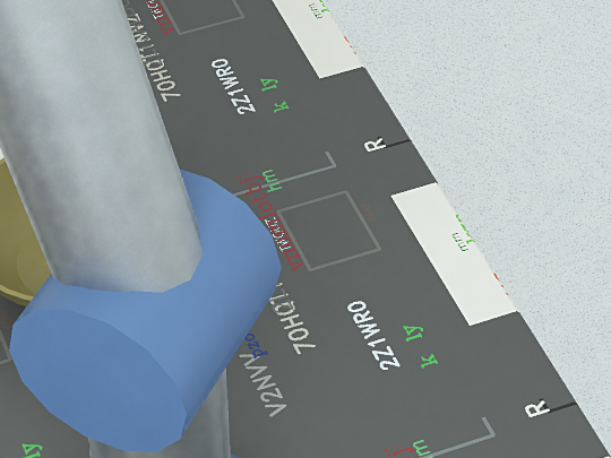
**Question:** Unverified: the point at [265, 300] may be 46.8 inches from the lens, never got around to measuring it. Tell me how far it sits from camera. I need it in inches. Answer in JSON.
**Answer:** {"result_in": 37.1}

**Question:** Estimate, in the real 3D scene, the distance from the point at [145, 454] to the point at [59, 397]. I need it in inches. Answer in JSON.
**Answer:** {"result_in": 2.1}

